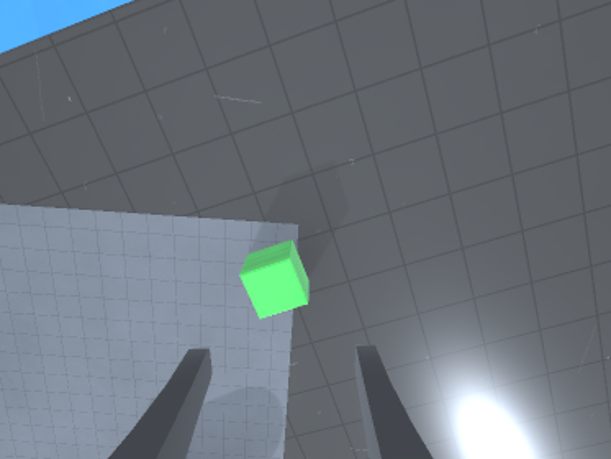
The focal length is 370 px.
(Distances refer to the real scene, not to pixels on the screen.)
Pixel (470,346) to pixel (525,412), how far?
about 6.5 cm
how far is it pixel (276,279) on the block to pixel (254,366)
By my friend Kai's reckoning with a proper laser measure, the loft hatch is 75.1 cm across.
about 8.3 cm
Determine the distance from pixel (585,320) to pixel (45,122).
about 32.6 cm
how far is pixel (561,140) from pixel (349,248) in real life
about 12.4 cm
